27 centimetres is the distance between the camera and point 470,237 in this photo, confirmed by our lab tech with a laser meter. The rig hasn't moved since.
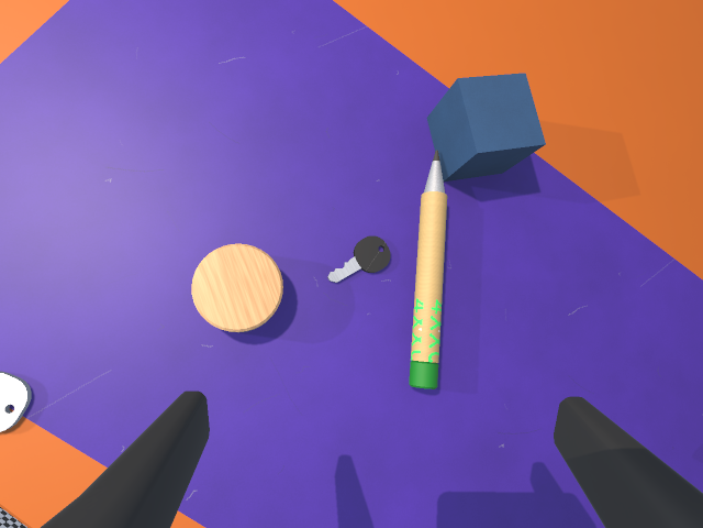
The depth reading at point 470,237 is 27 centimetres.
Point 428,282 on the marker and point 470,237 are 5 centimetres apart.
